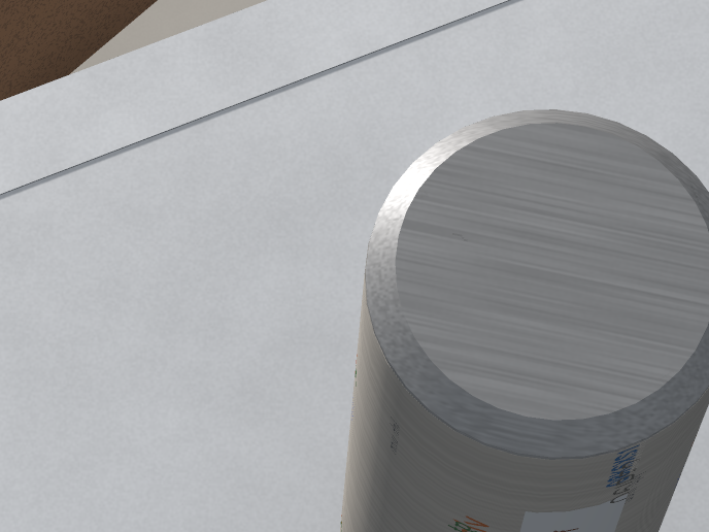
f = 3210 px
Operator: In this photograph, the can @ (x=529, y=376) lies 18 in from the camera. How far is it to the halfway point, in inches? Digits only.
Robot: 9
